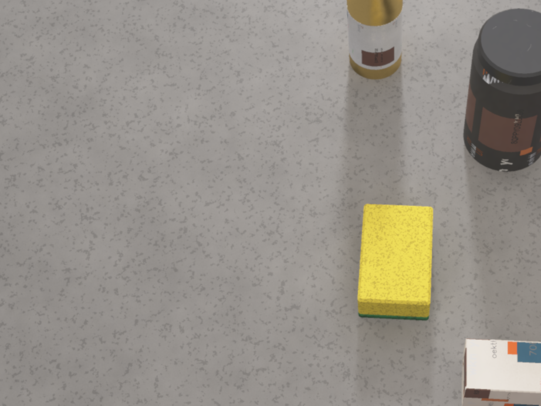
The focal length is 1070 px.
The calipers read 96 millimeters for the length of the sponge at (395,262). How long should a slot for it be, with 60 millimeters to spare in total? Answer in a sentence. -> That comes to 156 millimeters.
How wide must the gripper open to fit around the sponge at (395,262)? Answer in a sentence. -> The sponge at (395,262) has a width of 58 millimeters.
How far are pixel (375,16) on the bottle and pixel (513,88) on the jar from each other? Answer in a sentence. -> Going straight from pixel (375,16) on the bottle to pixel (513,88) on the jar covers 155 millimeters.
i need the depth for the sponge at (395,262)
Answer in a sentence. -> The sponge at (395,262) sits 877 millimeters from the camera.
